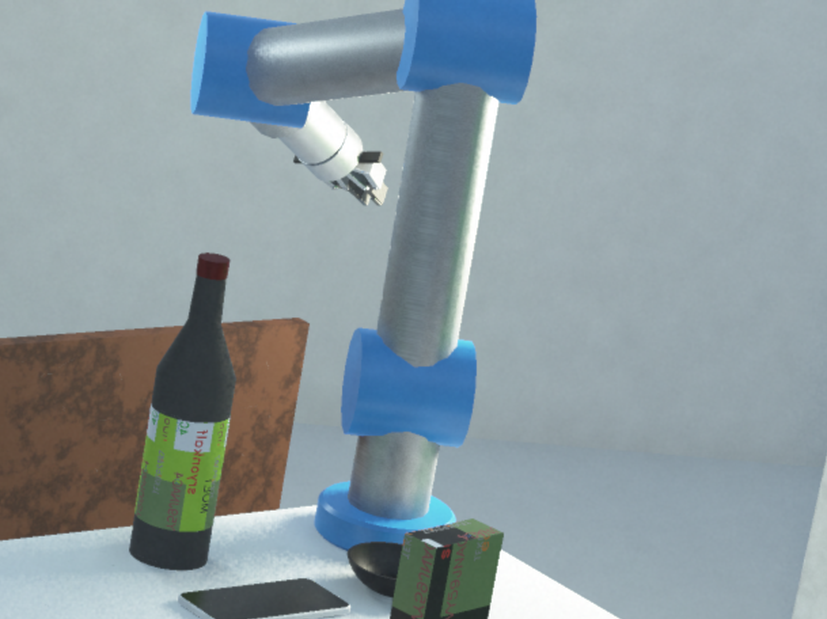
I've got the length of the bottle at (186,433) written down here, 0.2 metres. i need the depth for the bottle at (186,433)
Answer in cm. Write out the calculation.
Actual size ≈ 20.0 cm (as stated)
Edges: (166, 567), (214, 253)
Size in the image = √((214 - 166)² + (567 - 253)²) = 318 px
Focal length ≈ 3490 px
Distance = focal length · actual size / size in the image = 3490 · 20.0 / 318 = 219.5 cm
